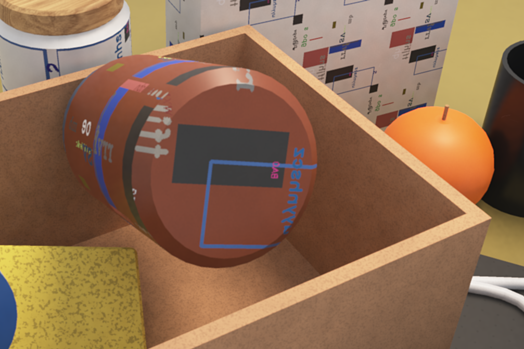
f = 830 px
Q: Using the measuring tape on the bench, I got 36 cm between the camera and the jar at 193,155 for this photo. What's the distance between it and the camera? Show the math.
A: Distance from the camera ~ 36.0 cm (given)
So the depth is 36.0 cm.
